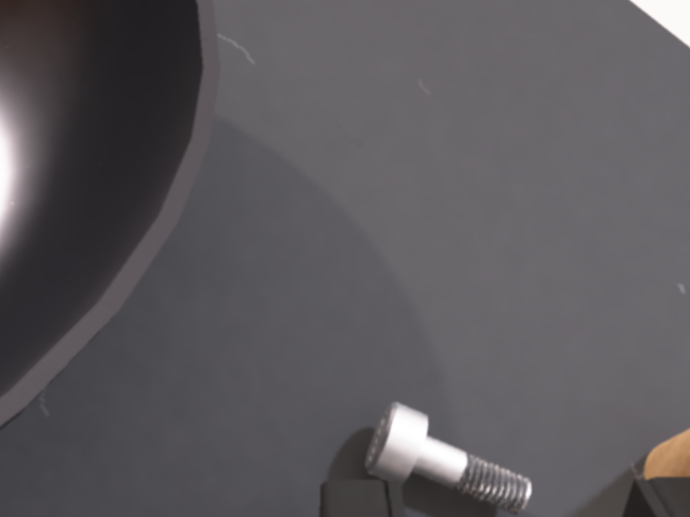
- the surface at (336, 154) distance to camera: 19.1 centimetres
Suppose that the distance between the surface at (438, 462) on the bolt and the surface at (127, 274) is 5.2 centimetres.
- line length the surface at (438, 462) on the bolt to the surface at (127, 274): 5.2 centimetres
